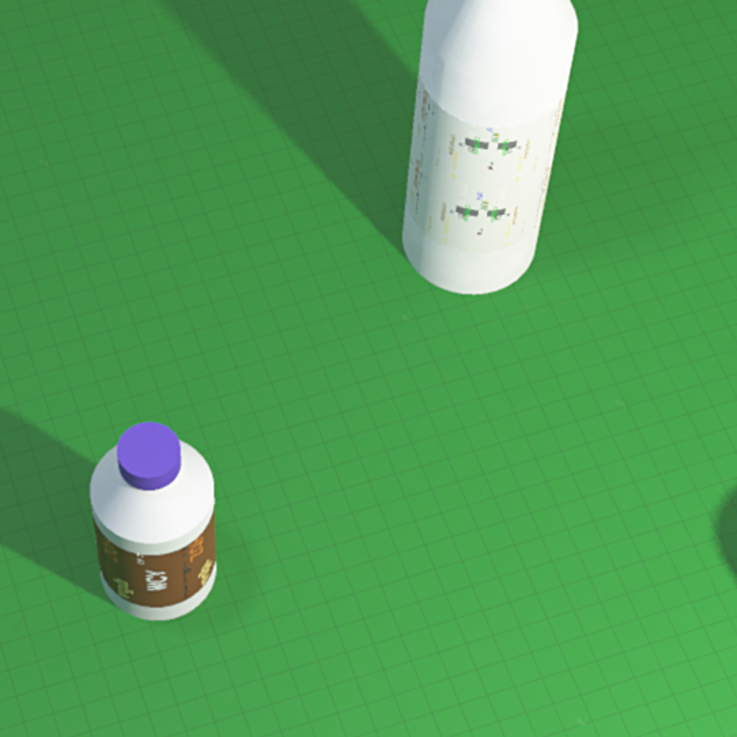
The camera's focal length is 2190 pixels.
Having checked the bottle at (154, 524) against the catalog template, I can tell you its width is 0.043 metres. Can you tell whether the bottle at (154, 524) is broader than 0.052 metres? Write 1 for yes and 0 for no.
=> 0
